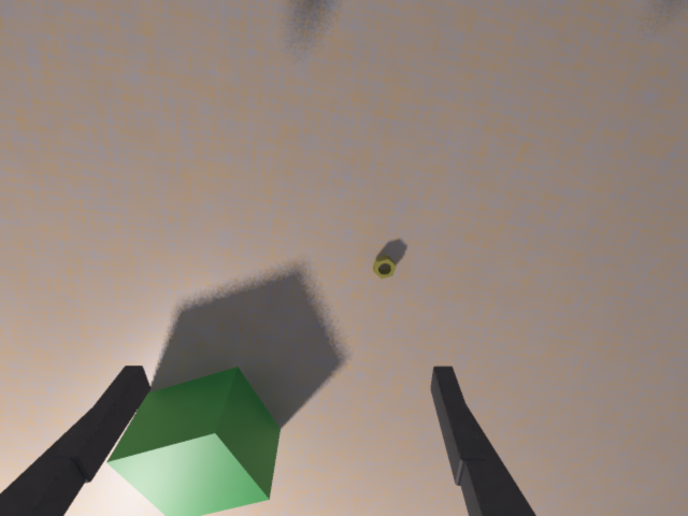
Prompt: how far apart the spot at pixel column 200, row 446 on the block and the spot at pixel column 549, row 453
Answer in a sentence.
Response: As the crow flies, the spot at pixel column 200, row 446 on the block to the spot at pixel column 549, row 453 is 0.229m.

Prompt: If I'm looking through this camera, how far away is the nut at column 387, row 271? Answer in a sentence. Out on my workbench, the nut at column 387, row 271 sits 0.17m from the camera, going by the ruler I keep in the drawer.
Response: Seen from the camera, the nut at column 387, row 271 lies at a depth of 0.17m.

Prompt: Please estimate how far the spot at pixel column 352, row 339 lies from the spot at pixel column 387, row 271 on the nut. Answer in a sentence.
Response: The straight-line distance between the spot at pixel column 387, row 271 on the nut and the spot at pixel column 352, row 339 is 0.047m.

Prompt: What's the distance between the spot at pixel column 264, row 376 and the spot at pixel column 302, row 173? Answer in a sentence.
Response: The segment joining the spot at pixel column 264, row 376 and the spot at pixel column 302, row 173 has a length of 0.122m.

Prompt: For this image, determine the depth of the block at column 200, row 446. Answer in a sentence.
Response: The camera is separated from the block at column 200, row 446 by 0.167m.

